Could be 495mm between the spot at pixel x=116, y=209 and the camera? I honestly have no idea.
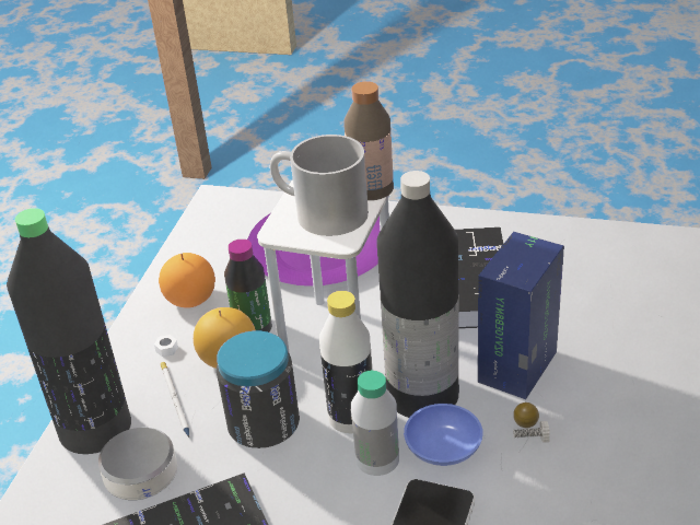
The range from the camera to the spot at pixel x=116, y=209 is 2865mm.
